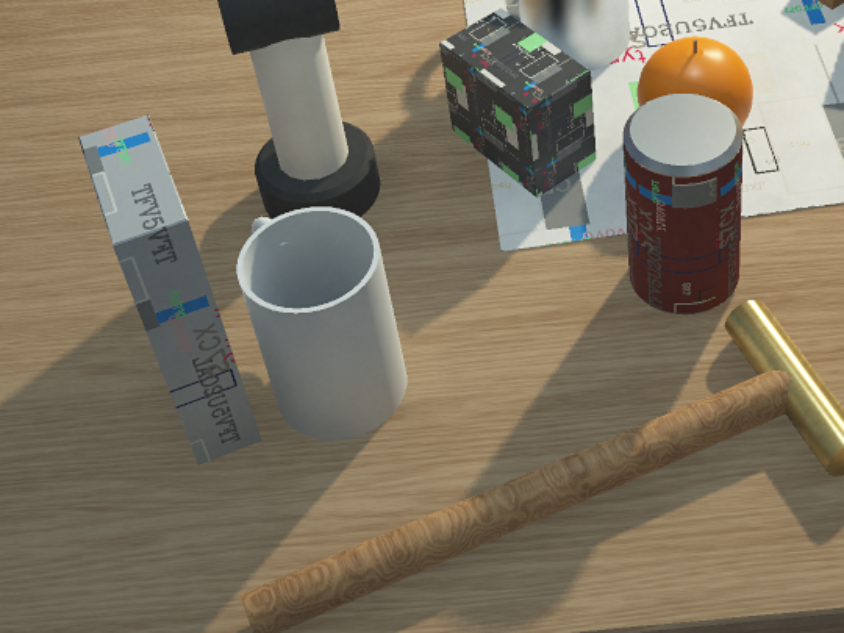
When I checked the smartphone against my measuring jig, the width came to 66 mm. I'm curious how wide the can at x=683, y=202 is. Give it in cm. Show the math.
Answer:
Depth ≈ 85.6 cm
Endpoints: (625, 203), (740, 203)
Apparent span = 740 - 625 = 115 px
Focal length ≈ 1540 px
Real span = depth × apparent span / focal length = 85.6 × 115 / 1540 = 6.4 cm
